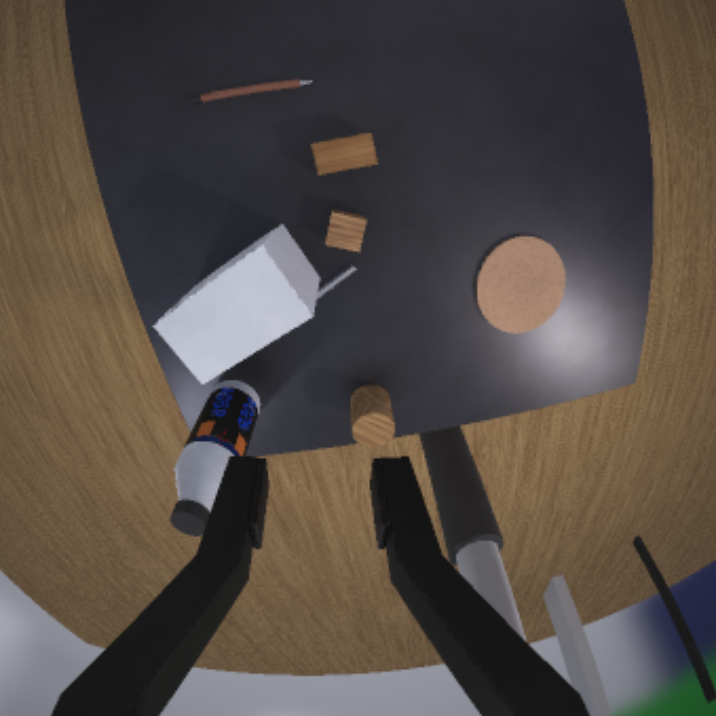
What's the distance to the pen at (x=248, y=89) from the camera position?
approximately 258 mm
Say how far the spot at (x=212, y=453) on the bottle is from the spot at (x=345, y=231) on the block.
approximately 212 mm
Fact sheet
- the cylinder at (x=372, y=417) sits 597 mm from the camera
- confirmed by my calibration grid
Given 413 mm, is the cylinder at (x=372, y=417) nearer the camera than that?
no
